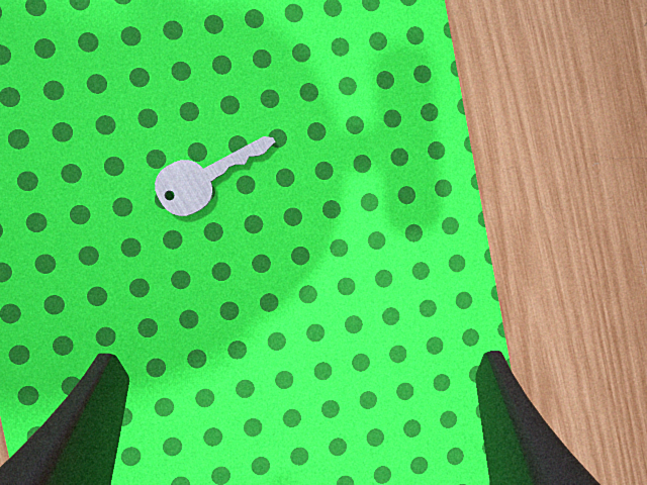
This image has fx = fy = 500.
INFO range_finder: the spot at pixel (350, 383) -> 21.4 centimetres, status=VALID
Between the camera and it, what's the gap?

21.4 centimetres

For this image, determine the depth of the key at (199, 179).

20.2 centimetres

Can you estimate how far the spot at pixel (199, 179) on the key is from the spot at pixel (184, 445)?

10.9 centimetres

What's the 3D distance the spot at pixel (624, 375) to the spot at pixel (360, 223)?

14.2 centimetres

